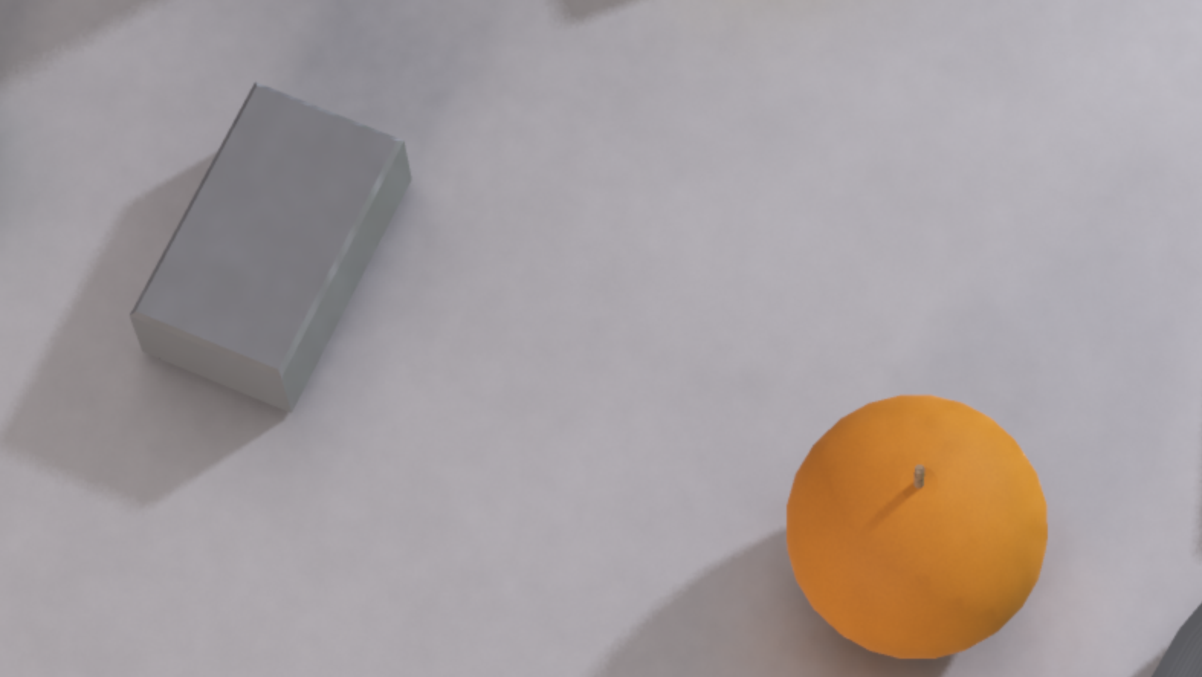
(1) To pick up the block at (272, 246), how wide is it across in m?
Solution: 0.049 meters
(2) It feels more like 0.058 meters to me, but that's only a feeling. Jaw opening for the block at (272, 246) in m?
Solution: 0.049 meters
